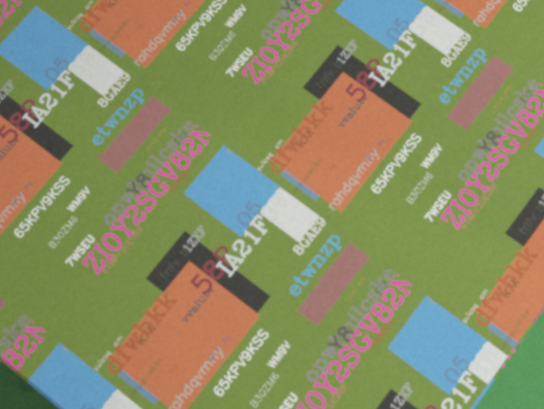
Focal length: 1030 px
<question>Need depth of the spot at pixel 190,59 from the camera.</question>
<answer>The depth is 282 millimeters.</answer>
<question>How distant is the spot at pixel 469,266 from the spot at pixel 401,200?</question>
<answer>About 25 millimeters apart.</answer>
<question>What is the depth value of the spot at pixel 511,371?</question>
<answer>About 314 millimeters from the camera.</answer>
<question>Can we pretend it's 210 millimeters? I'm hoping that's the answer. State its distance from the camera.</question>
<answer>Depth: 314 millimeters.</answer>
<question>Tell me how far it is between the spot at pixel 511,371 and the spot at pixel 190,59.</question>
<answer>roughly 135 millimeters</answer>
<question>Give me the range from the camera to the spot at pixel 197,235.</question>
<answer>Estimated at 269 millimeters.</answer>
